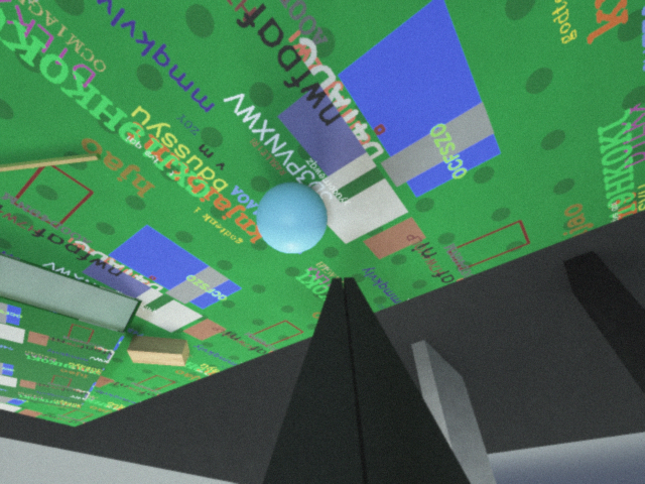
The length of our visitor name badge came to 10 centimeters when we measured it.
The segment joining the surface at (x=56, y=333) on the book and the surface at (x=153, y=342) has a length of 7.4 centimeters.
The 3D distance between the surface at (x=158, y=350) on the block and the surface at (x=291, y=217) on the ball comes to 21.6 centimeters.
